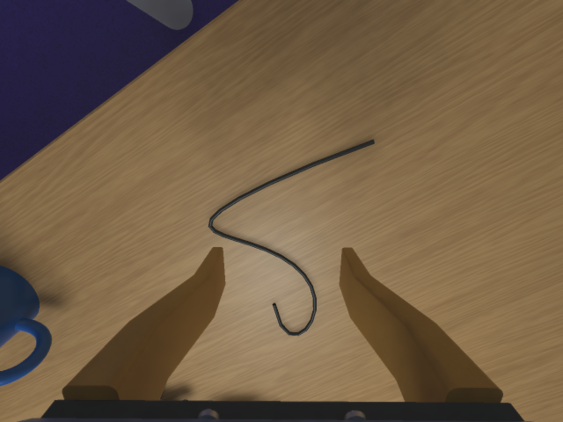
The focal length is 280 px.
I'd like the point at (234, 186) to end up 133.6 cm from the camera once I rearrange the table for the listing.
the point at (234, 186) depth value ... 21 cm.
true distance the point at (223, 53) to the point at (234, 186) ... 8.8 cm.
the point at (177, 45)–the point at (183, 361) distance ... 75 cm.
